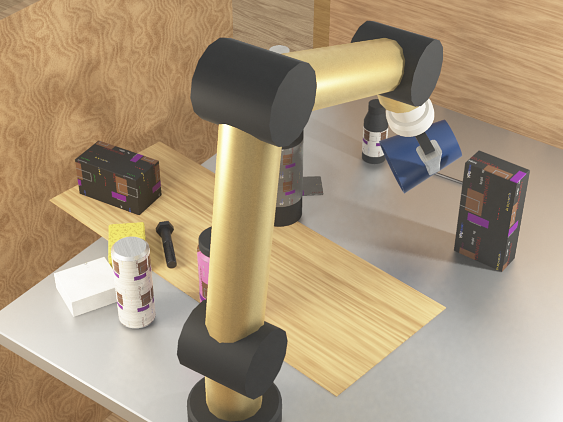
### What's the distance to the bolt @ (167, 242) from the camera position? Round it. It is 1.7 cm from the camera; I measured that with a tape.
Roughly 1.68 metres. The 1.7 cm figure must have the wrong number or unit.

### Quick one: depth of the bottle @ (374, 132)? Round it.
1.85 metres

